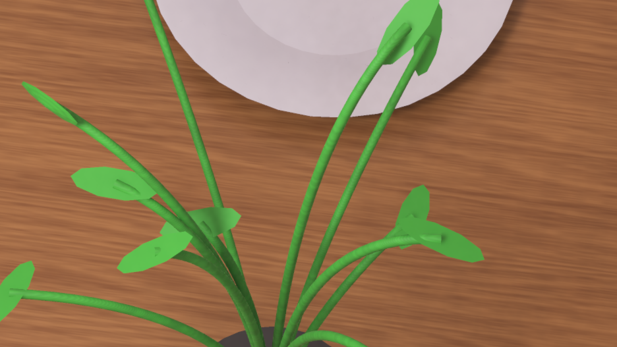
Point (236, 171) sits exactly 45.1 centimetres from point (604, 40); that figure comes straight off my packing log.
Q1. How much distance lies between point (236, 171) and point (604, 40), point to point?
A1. 45.1 centimetres

